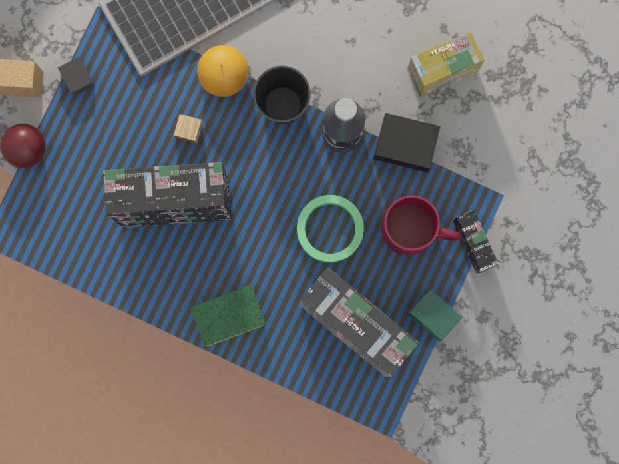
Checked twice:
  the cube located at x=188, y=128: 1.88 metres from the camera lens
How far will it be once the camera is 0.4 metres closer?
That would be 1.48 metres.
